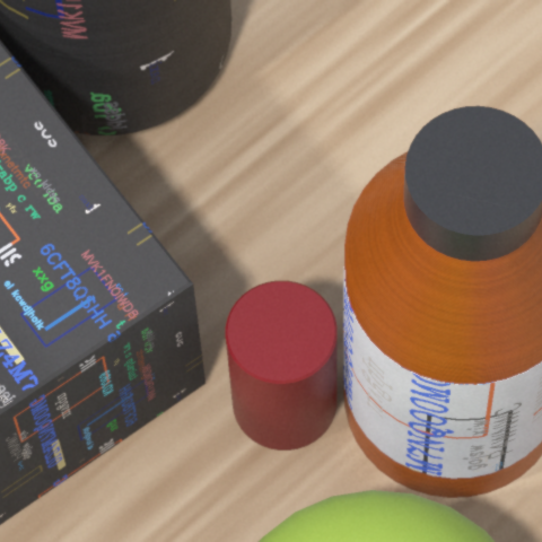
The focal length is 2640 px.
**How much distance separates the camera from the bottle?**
approx. 563 mm

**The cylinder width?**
approx. 26 mm

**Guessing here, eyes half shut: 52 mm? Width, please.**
approx. 26 mm

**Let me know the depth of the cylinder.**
approx. 619 mm

